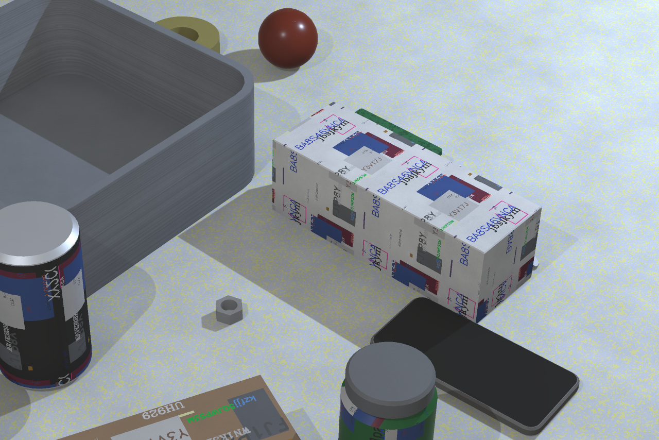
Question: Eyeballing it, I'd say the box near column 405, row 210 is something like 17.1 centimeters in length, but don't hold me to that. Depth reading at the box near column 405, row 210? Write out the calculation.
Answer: Physical size ≈ 22.5 cm
Endpoints: (272, 144), (531, 276)
Apparent size = √((531 − 272)² + (276 − 144)²) = 291 px
Focal length ≈ 1440 px
Depth = focal length × physical size ÷ apparent size = 1440 × 22.5 ÷ 291 = 111.3 cm
